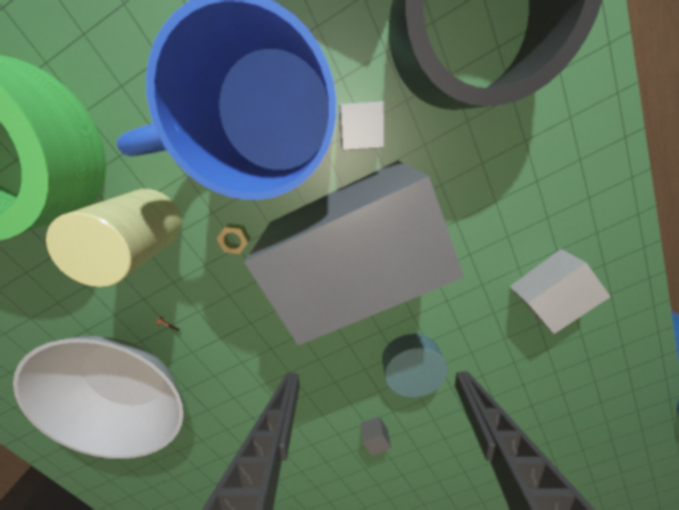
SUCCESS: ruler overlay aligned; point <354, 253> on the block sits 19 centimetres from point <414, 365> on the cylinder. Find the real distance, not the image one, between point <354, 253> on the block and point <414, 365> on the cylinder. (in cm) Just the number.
19
